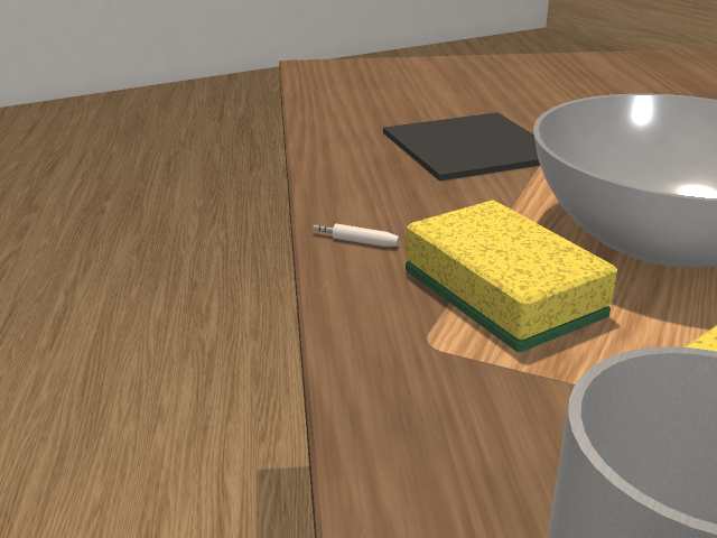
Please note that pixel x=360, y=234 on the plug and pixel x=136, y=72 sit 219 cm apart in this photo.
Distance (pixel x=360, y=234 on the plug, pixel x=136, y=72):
219 cm
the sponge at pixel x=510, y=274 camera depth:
30 cm
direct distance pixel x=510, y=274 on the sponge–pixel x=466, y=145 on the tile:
18 cm
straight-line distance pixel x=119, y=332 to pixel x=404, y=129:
91 cm
